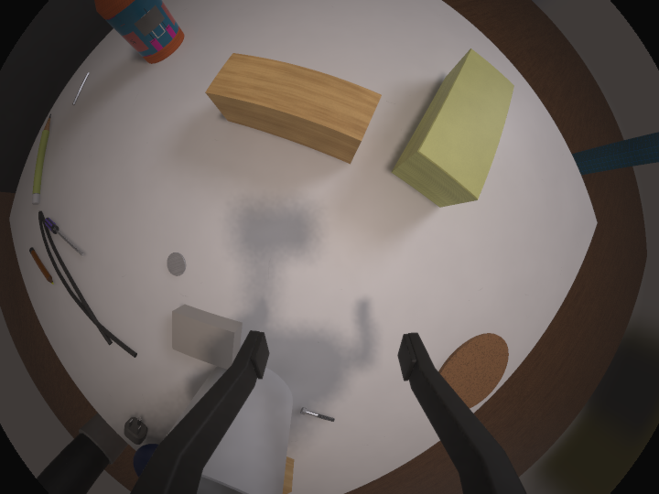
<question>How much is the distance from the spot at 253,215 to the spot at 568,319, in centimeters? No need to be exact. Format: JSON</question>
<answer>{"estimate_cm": 227}</answer>
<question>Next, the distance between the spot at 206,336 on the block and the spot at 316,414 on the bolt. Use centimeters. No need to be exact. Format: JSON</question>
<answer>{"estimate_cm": 11}</answer>
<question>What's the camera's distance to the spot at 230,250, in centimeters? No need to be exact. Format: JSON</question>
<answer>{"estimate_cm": 16}</answer>
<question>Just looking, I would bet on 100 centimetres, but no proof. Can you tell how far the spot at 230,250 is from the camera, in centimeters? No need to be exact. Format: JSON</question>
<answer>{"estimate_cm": 16}</answer>
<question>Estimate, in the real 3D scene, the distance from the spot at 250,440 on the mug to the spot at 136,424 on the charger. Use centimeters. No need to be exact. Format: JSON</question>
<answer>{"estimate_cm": 23}</answer>
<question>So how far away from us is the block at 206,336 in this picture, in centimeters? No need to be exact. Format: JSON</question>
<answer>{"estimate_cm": 14}</answer>
